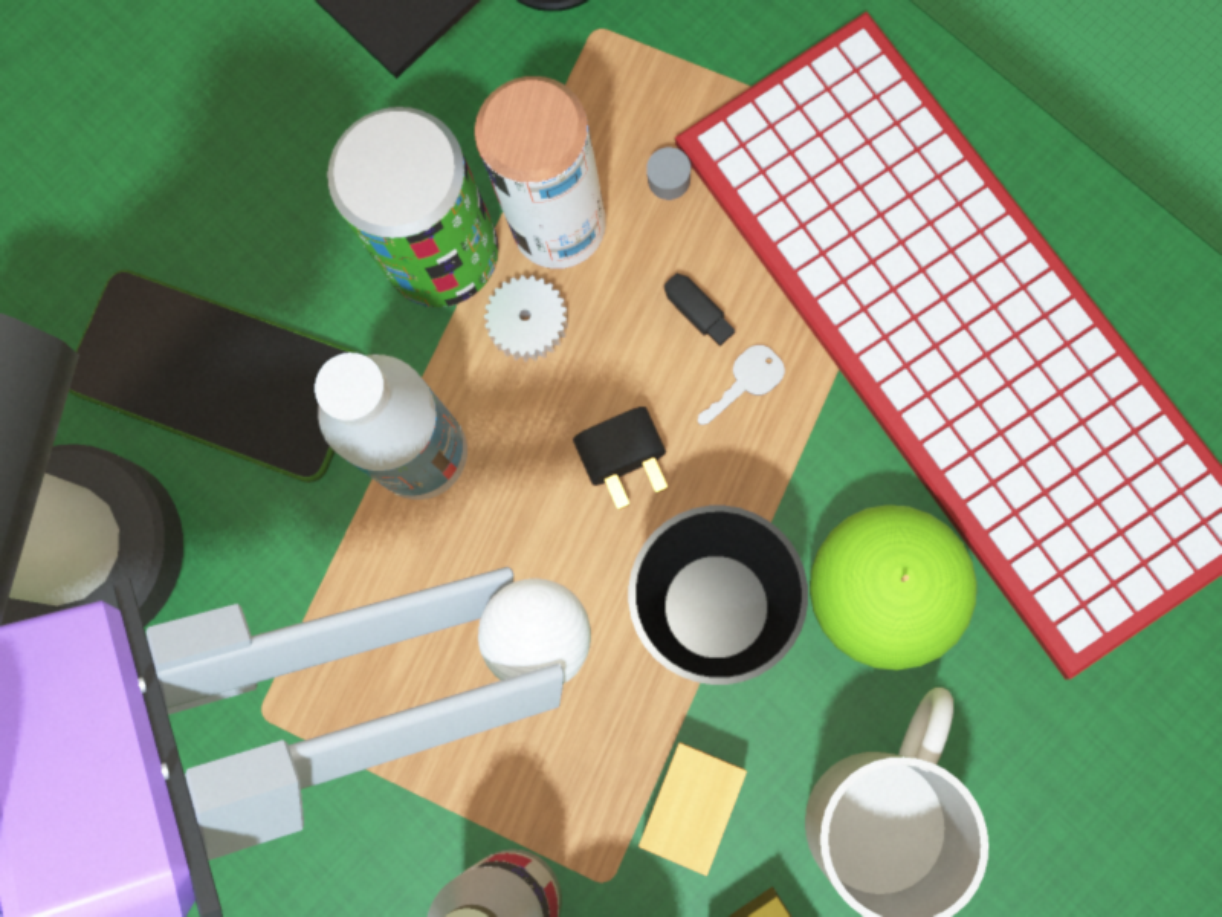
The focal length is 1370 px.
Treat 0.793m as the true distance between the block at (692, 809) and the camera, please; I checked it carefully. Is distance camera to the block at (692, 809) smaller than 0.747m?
no
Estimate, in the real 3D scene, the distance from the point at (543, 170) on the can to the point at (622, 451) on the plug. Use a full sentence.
Between the point at (543, 170) on the can and the point at (622, 451) on the plug, the distance is 0.187m.
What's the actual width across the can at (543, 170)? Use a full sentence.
The span of the can at (543, 170) from edge to edge is 0.059m.
